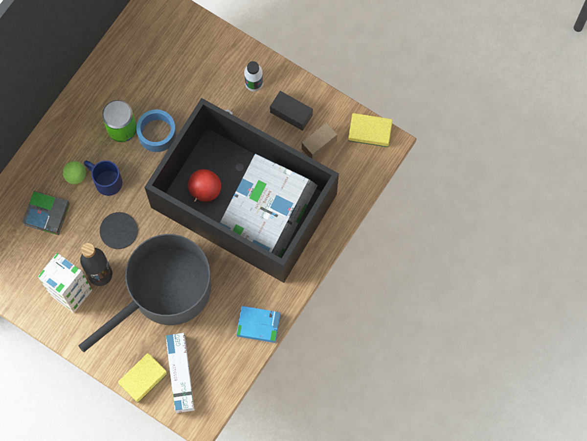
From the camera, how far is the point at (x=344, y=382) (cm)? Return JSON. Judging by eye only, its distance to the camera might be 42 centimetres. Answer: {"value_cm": 420}
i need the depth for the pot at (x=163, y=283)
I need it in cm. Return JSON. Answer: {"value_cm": 364}
